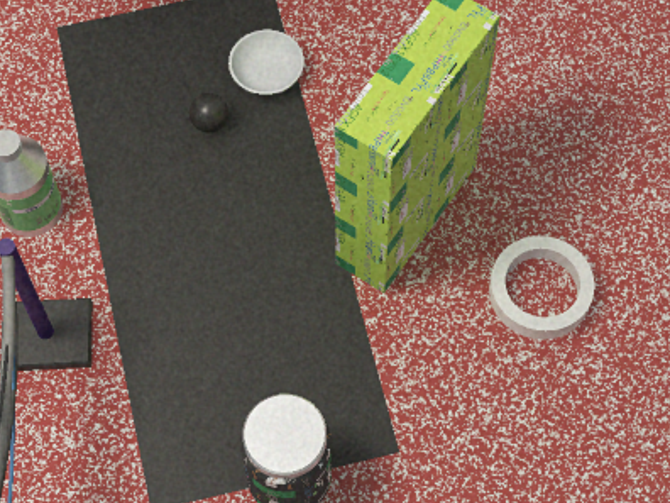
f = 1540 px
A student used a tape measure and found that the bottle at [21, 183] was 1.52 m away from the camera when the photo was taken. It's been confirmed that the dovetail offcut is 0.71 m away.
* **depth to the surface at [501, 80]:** 1.69 m.
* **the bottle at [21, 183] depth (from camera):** 1.52 m.
